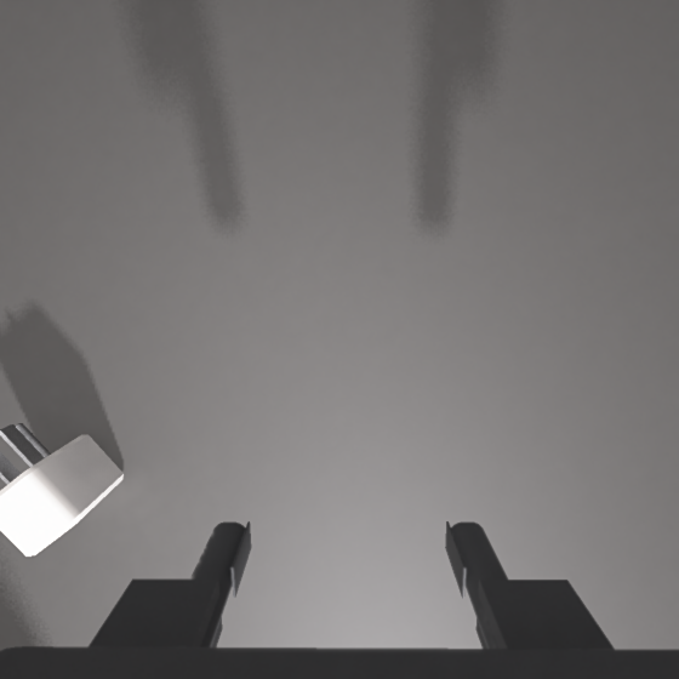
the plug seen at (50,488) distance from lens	157 mm.
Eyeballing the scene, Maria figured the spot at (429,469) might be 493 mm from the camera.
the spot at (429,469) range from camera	189 mm.
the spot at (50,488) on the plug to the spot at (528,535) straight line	200 mm.
